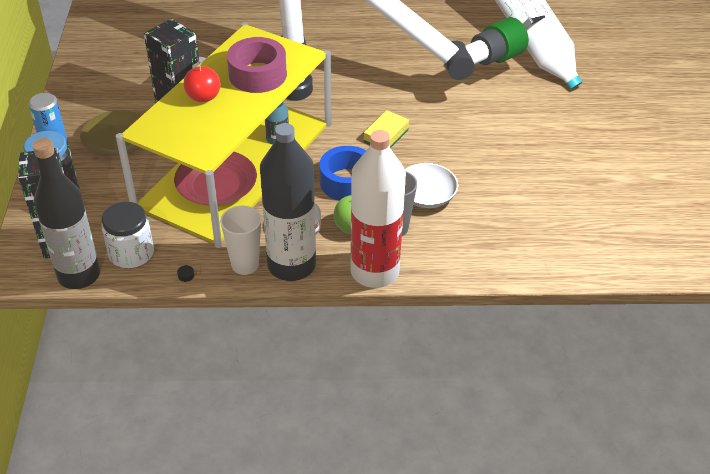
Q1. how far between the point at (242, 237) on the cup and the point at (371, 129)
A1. roughly 1.5 feet

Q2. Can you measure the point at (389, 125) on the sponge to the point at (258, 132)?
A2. Just about 0.9 feet.

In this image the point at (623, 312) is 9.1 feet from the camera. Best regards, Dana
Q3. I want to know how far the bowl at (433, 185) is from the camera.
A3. The camera is 7 feet from the bowl at (433, 185).

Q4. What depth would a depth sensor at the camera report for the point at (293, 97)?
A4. That's 7.6 feet.

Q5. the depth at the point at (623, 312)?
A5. You said it's 9.1 feet.

